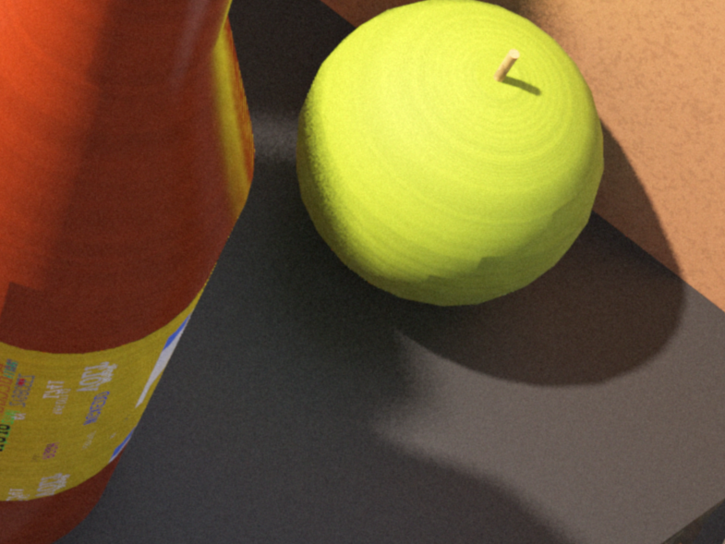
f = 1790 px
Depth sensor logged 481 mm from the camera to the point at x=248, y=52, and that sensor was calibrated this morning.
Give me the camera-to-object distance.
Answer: The point at x=248, y=52 has a depth from the camera of 481 mm.
